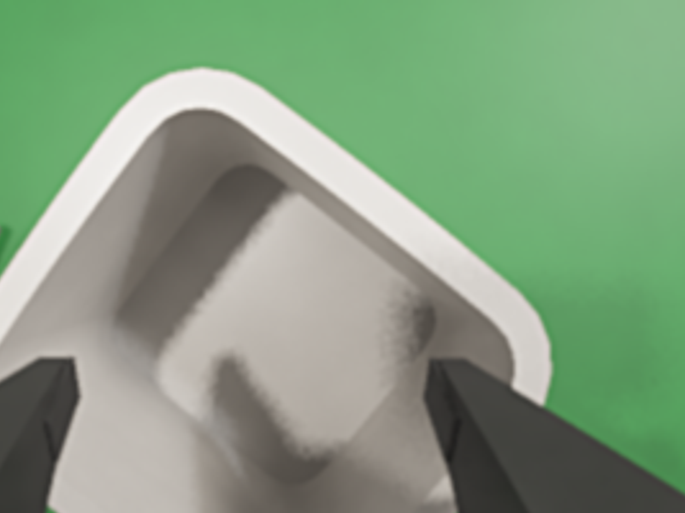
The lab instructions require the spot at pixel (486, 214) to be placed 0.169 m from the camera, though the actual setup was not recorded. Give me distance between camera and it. About 0.206 m from the camera.
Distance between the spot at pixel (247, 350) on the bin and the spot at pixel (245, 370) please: Approximately 0.006 m.
